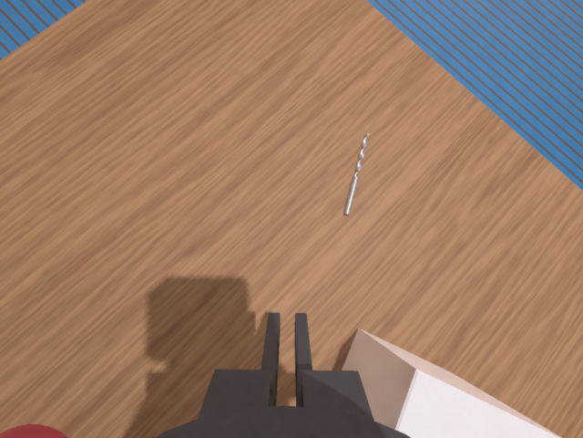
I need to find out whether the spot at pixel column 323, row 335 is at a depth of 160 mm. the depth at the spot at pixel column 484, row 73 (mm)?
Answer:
Relative to the camera, the spot at pixel column 484, row 73 sits at a depth of 1150 mm.
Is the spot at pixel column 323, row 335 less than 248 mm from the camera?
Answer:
yes
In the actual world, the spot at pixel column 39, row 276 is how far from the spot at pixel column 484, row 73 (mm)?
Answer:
Measured point to point, the spot at pixel column 39, row 276 and the spot at pixel column 484, row 73 are 1493 mm apart.
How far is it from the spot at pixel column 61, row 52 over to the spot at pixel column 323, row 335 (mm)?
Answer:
A straight line from the spot at pixel column 61, row 52 to the spot at pixel column 323, row 335 would be 266 mm long.
